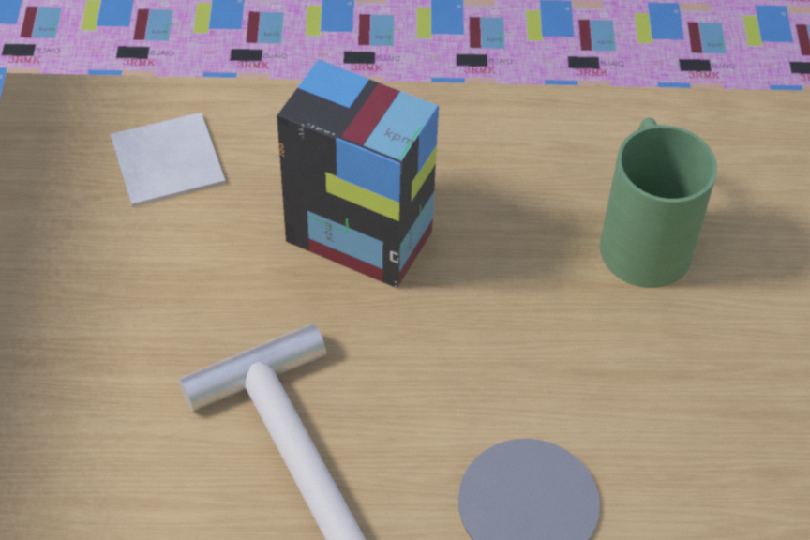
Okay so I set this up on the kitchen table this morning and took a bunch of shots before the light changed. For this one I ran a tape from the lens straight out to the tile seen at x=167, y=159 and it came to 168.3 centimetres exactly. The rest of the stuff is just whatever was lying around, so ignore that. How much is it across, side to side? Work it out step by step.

Depth = 168.3 cm (your figure)
Edge pixels: (122, 170), (213, 147)
Span in pixels = sqrt((213 - 122)^2 + (170 - 147)^2) = 94 px
Focal length: about 1540 px
Actual span = depth * span in pixels / focal length = 168.3 * 94 / 1540 = 10.3 cm
